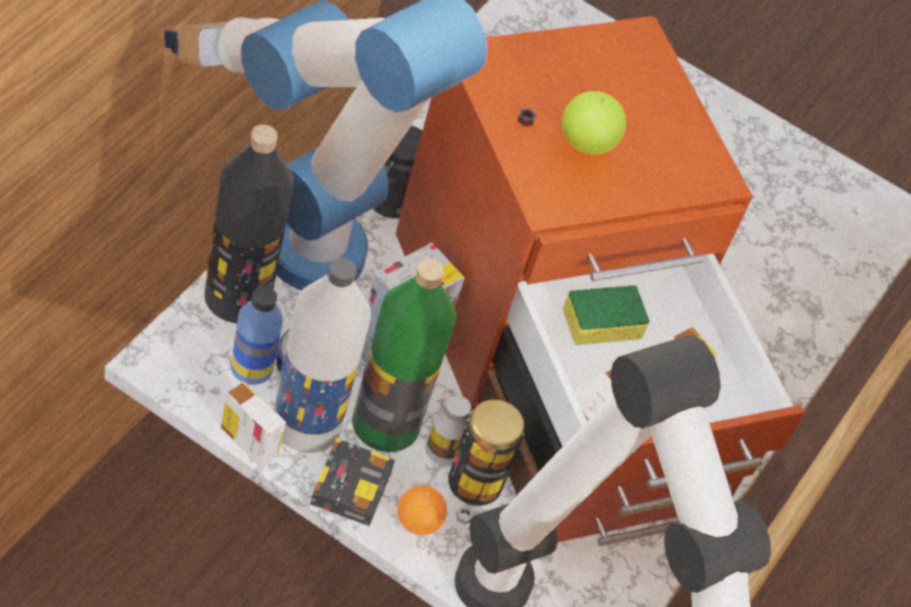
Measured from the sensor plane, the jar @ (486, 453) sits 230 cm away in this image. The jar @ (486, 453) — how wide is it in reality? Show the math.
Depth: about 230.0 cm (from the question)
Opposite edges: (459, 443), (512, 462)
Size in pixels = sqrt((512 - 459)^2 + (462 - 443)^2) = 56 px
Focal length: about 1910 px
True size = depth * size in pixels / focal length = 230.0 * 56 / 1910 = 6.7 cm
